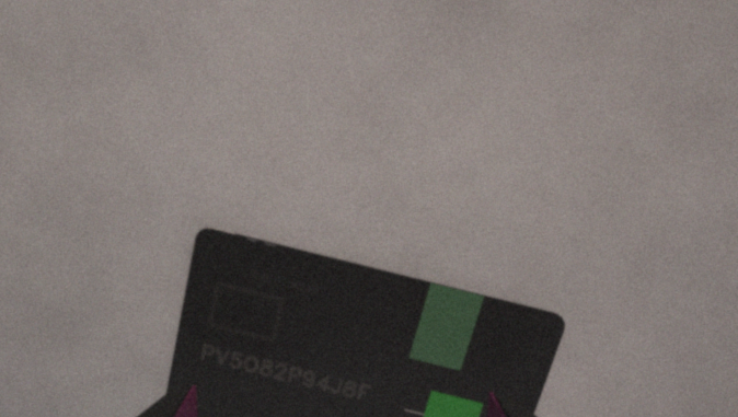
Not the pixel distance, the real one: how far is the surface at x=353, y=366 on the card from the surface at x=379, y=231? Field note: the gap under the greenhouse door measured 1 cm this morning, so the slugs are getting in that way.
3.3 cm
